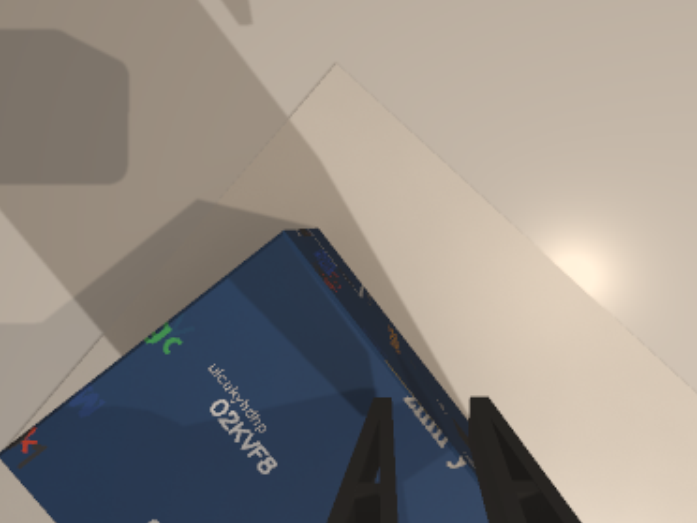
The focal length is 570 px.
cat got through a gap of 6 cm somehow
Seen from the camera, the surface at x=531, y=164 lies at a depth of 18 cm.
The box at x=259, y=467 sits 12 cm from the camera.
